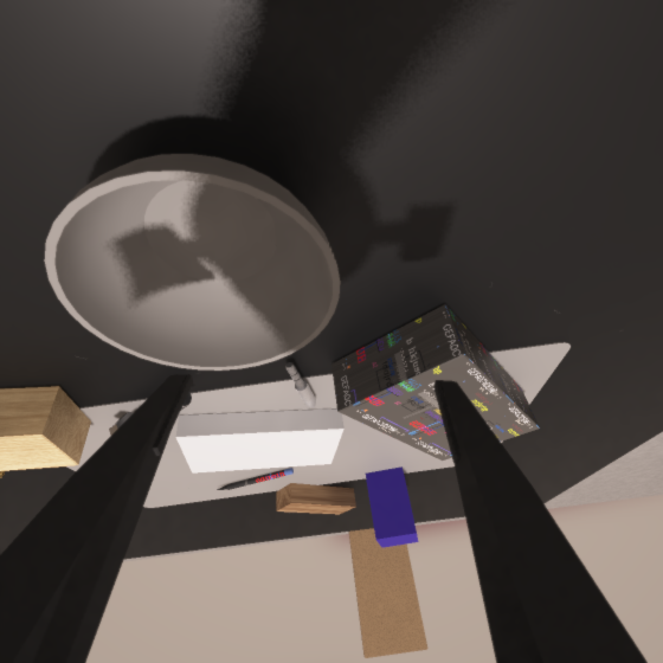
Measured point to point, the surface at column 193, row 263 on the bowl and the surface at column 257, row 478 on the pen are 33.8 centimetres apart.
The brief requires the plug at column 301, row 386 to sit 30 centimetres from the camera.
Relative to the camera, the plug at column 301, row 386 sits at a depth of 29 centimetres.
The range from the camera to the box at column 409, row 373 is 23.8 centimetres.
